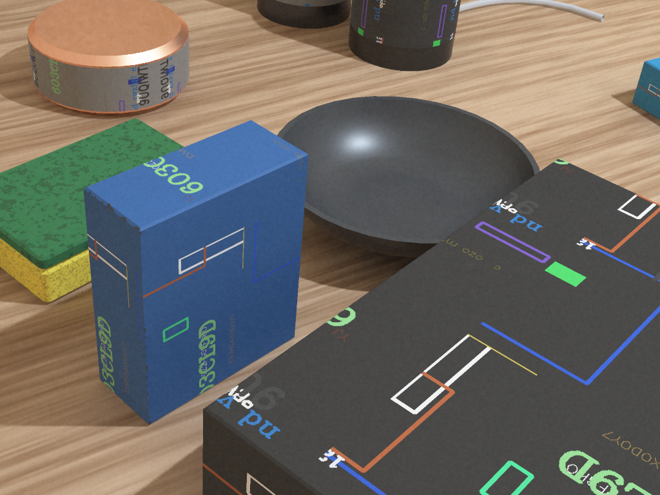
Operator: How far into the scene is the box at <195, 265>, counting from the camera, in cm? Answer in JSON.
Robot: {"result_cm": 32.6}
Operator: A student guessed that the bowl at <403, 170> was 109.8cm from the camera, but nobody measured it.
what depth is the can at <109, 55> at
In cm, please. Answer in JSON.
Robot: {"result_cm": 49.9}
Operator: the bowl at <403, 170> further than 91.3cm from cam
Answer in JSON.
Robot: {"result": false}
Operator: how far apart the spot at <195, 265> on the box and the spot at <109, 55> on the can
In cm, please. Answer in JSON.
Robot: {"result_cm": 21.3}
